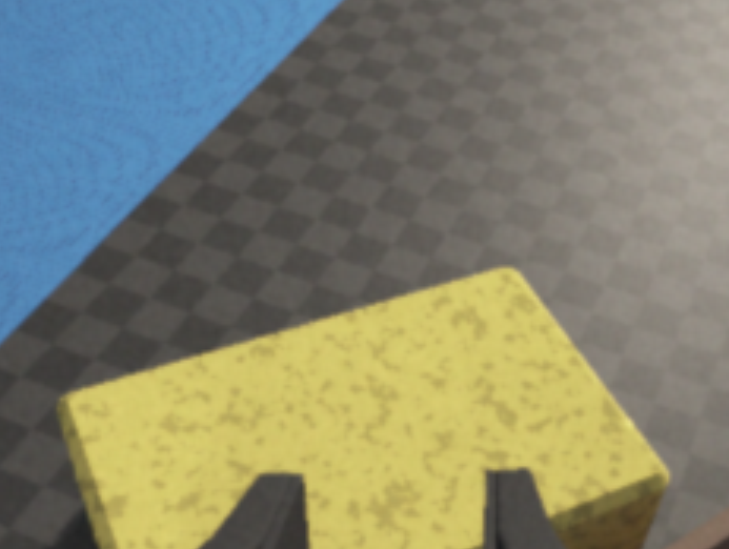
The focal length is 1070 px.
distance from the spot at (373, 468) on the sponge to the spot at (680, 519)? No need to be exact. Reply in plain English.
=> ~3 in
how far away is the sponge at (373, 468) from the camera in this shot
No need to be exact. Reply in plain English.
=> The sponge at (373, 468) sits about 7 in away.
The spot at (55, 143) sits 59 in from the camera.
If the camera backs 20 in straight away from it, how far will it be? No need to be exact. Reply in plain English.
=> It works out to 79 in.
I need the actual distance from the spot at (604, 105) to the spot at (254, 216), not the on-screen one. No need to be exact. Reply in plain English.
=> I get 4 in.
